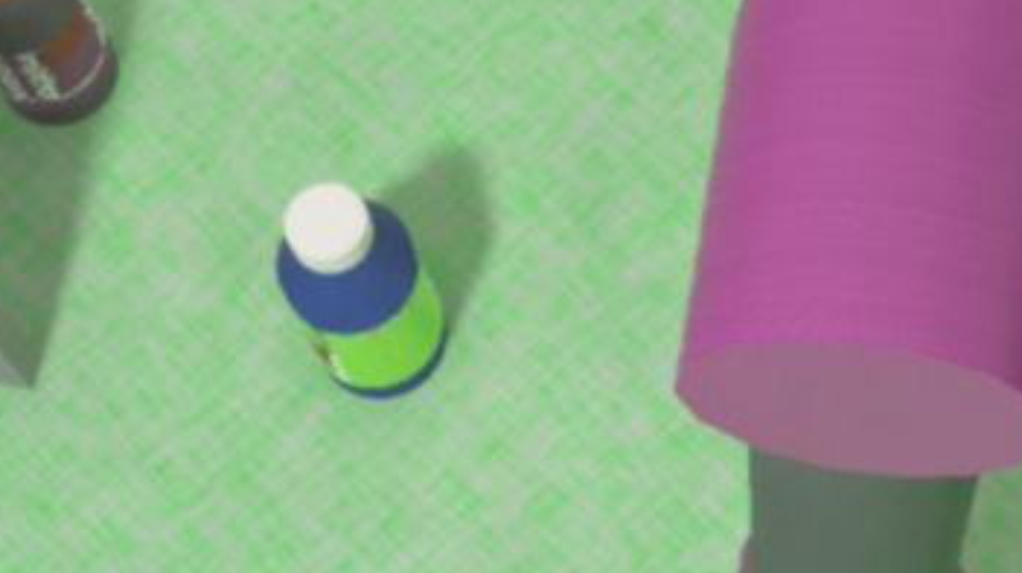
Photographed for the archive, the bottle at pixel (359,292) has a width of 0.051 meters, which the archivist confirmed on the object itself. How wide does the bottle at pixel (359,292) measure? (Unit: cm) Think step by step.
True span = 5.1 cm (your figure)
No estimate is needed, so the answer is 5.1 cm.
